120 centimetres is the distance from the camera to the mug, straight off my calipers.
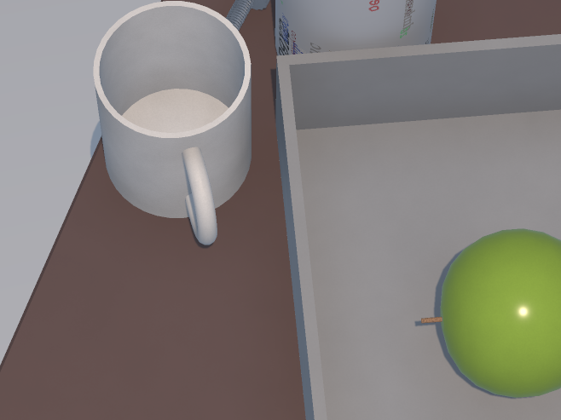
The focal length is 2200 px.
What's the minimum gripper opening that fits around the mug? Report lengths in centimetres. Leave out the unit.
7.8
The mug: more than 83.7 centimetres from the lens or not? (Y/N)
Y
